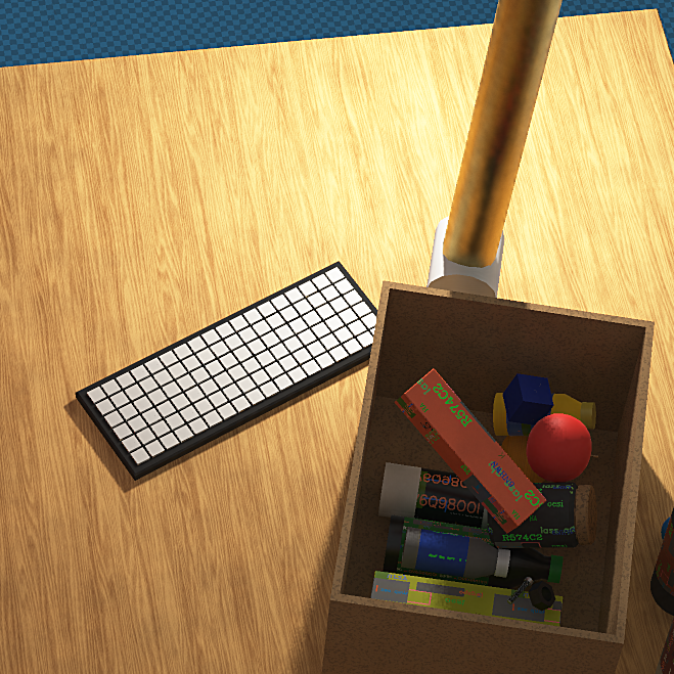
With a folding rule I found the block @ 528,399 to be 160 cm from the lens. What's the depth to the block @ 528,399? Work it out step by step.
Depth ≈ 160.0 cm (from the question)
There's nothing to calculate: the depth is 160.0 cm.
